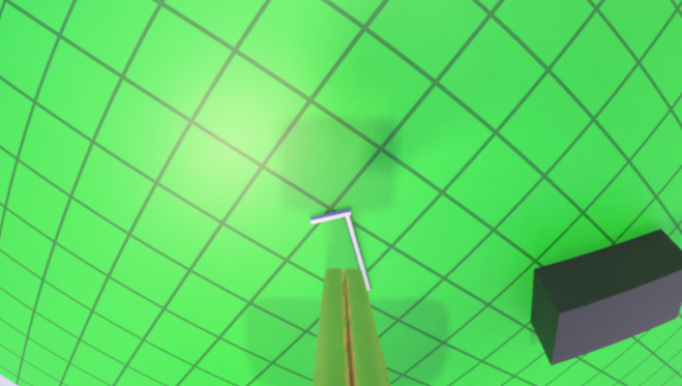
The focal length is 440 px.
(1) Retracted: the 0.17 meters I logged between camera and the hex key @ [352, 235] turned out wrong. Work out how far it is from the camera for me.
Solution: 0.242 meters
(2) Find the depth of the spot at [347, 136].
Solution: 0.218 meters
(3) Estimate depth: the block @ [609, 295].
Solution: 0.226 meters
